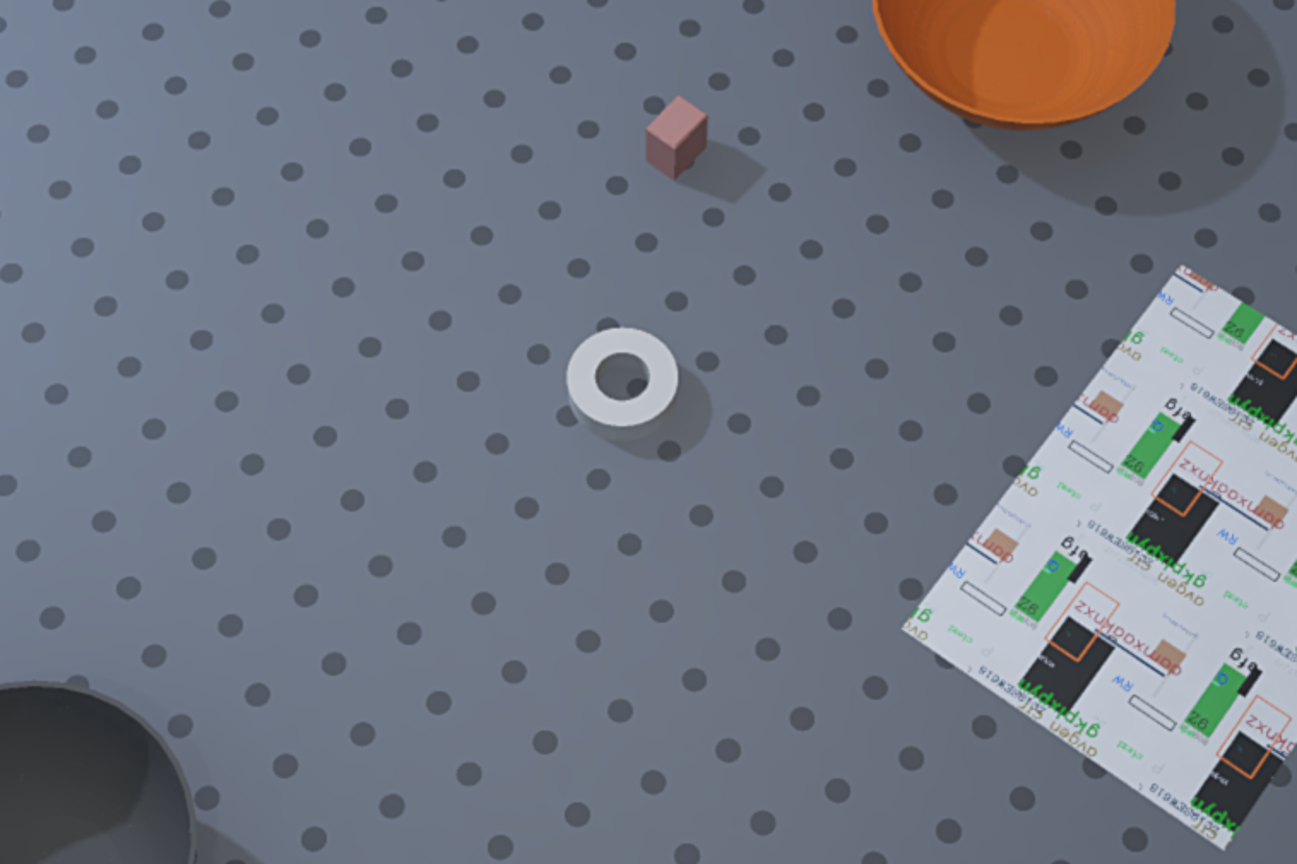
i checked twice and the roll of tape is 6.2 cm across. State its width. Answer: 6.2 cm
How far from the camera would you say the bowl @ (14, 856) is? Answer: About 102.5 cm
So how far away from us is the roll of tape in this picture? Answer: About 112.5 cm
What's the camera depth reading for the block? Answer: About 115.6 cm
